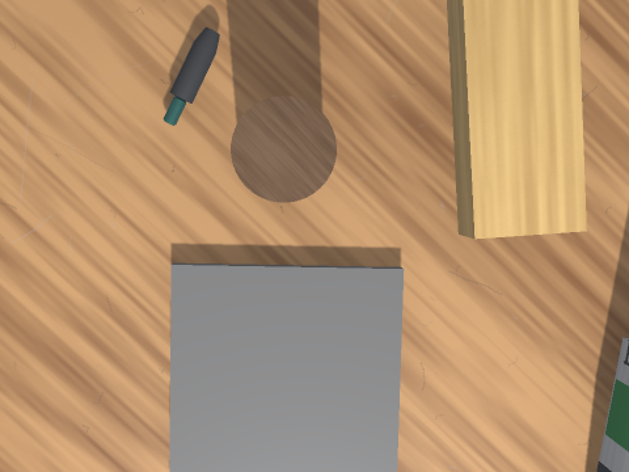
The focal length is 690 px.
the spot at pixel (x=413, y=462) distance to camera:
29 cm
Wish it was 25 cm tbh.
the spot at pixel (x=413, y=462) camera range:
29 cm
